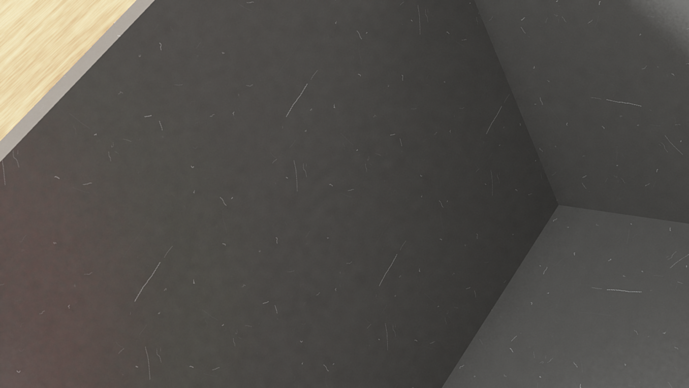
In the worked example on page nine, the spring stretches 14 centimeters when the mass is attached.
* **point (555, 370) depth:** 52.8 centimeters
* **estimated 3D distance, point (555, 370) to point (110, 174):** 21.3 centimeters
